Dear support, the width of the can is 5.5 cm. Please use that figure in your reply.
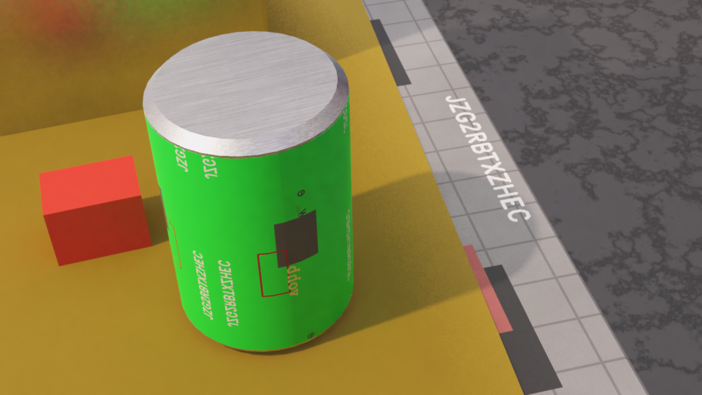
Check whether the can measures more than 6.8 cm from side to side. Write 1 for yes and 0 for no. 0
